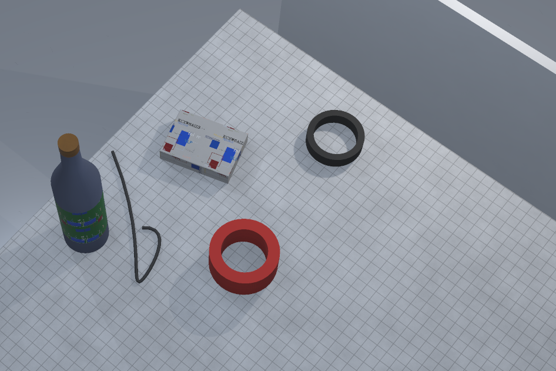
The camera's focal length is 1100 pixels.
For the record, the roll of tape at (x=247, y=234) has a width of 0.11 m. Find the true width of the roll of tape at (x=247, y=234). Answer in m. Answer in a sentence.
No need to estimate: it's 0.11 m.

